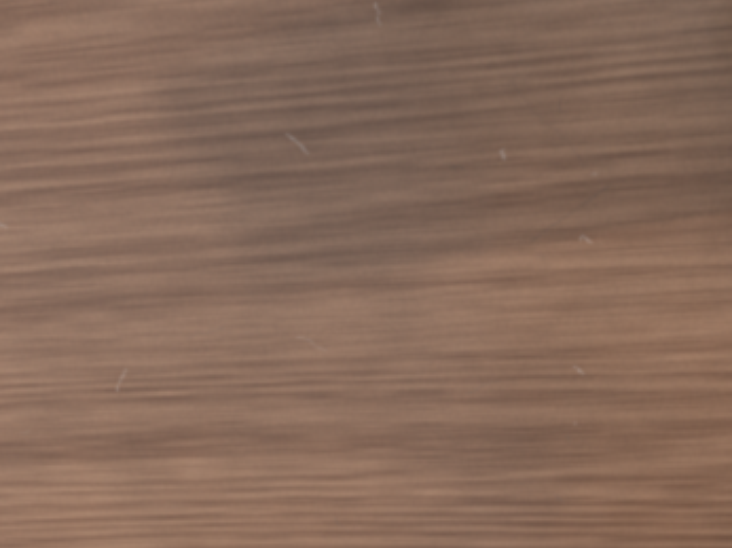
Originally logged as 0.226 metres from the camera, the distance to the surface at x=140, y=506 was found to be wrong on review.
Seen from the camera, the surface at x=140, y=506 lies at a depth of 0.297 metres.
